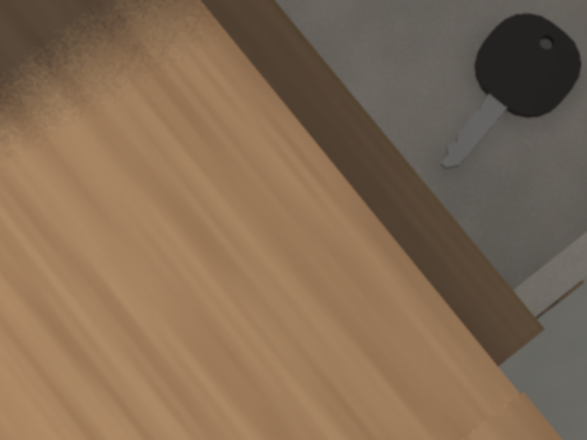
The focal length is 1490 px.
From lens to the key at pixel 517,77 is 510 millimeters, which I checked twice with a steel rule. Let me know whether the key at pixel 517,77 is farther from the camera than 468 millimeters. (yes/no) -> yes
